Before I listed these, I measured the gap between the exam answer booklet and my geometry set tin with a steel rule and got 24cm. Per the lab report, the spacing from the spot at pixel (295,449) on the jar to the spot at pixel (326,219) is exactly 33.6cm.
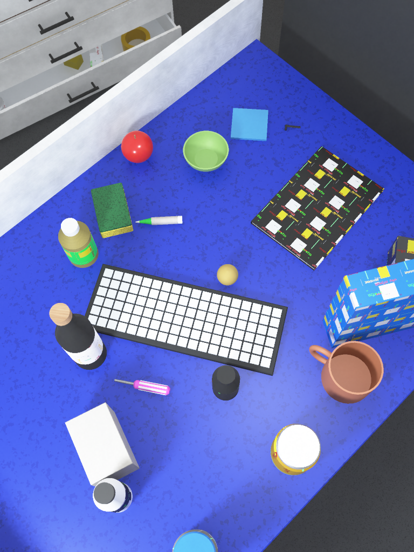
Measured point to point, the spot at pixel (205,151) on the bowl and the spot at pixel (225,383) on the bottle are 37.3cm apart.
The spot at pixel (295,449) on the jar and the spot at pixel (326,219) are 33.6cm apart.
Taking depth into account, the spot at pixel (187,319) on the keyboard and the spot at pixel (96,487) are 24.9cm apart.
